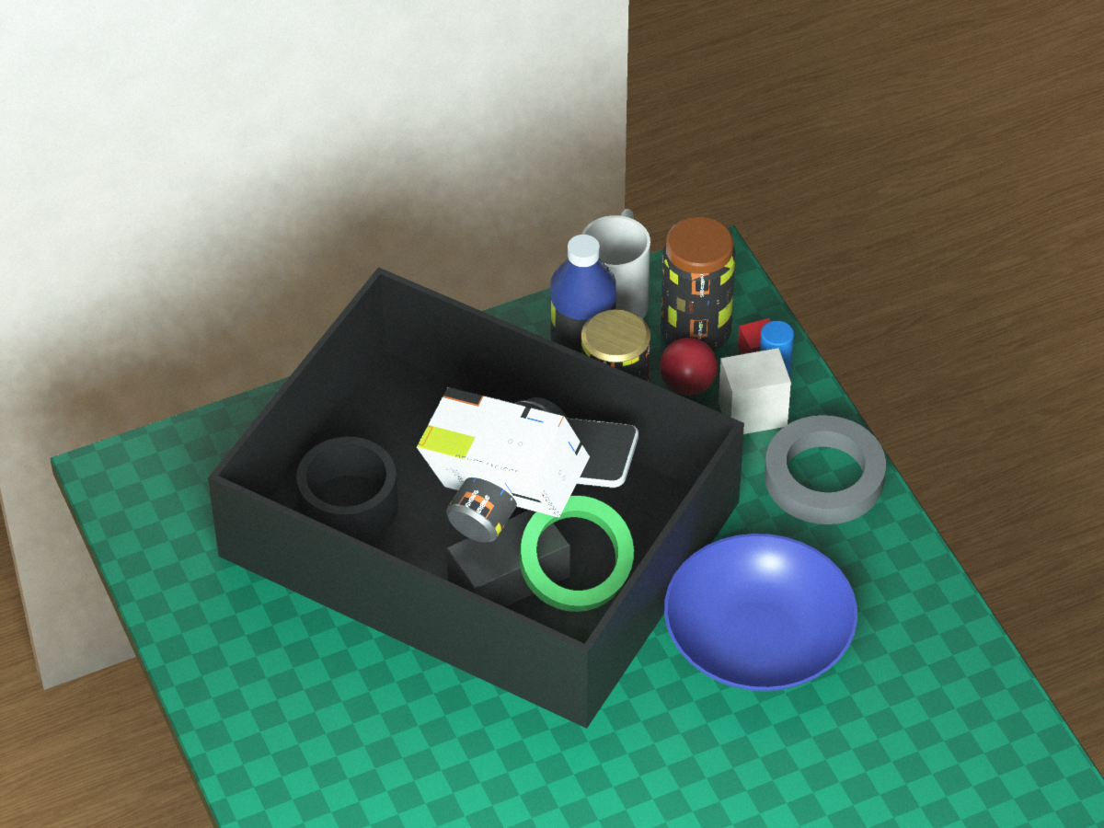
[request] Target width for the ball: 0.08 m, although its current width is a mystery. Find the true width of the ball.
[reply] It measures about 0.06 m.
